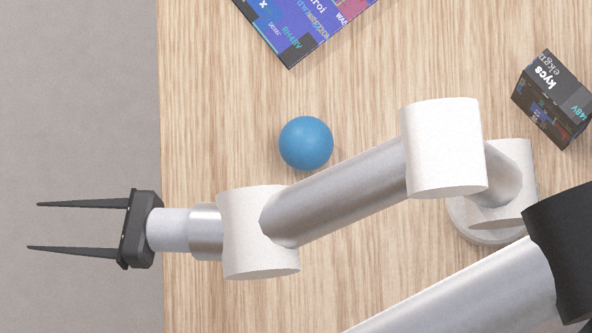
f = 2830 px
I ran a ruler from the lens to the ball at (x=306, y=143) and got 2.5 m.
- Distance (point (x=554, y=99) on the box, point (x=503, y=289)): 0.5 m.
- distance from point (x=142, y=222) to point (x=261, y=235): 0.1 m.
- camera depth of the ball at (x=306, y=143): 2.5 m.
